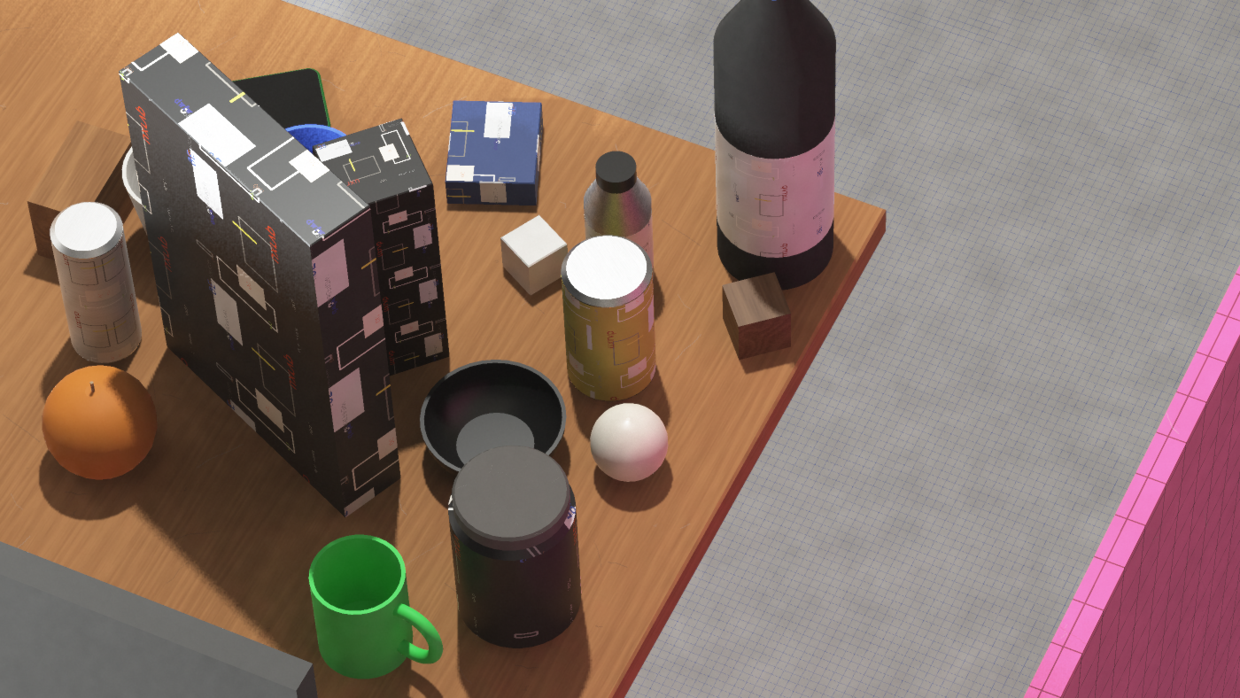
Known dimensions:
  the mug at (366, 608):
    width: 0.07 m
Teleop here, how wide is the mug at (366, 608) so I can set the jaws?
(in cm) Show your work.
Actual span = 7.0 cm (from the question)
So the width is 7.0 cm.
